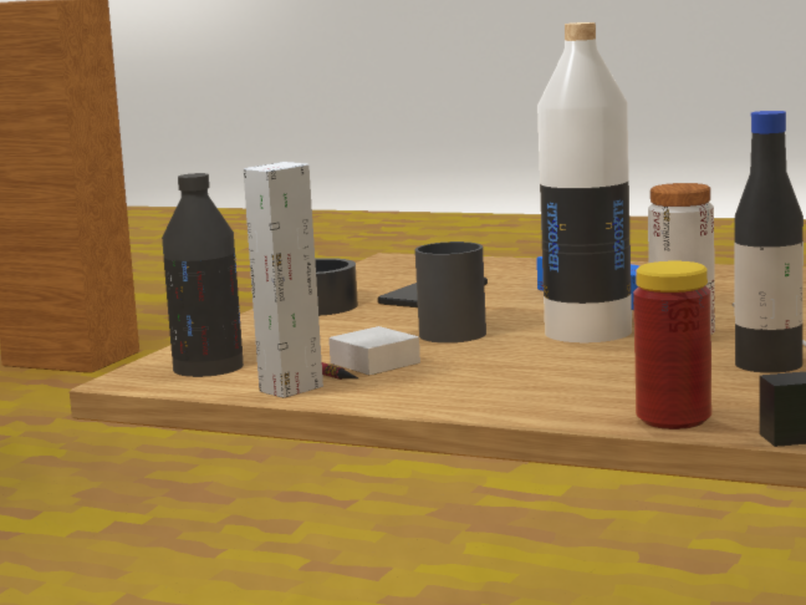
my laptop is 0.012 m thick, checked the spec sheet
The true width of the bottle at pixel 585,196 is 0.09 m.
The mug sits 1.58 m from the camera.
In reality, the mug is 0.07 m wide.
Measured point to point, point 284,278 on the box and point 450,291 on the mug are 0.24 m apart.
